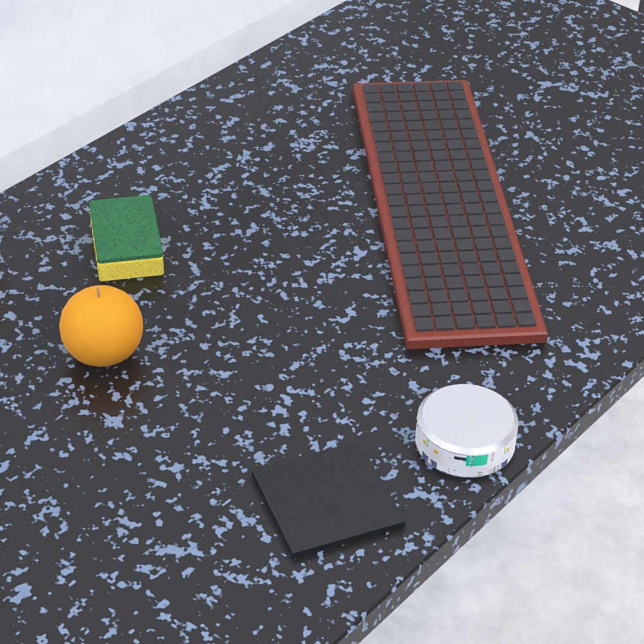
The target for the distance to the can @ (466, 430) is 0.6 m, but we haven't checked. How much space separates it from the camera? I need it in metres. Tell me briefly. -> The can @ (466, 430) has a depth from the camera of 1.3 m.
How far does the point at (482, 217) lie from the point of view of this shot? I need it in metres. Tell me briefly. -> The point at (482, 217) has a depth from the camera of 1.5 m.
